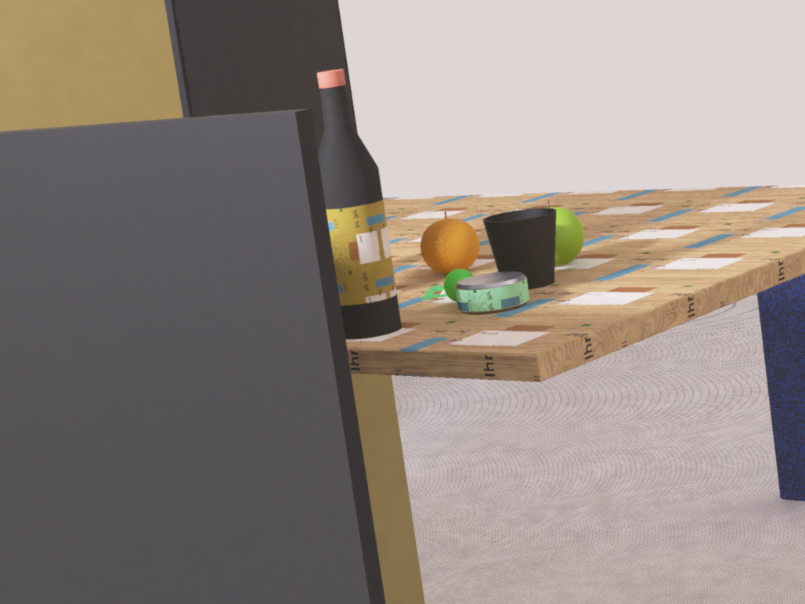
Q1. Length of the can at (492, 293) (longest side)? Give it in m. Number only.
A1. 0.08

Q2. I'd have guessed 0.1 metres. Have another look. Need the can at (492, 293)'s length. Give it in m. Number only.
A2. 0.08

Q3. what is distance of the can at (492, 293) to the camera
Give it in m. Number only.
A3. 2.29

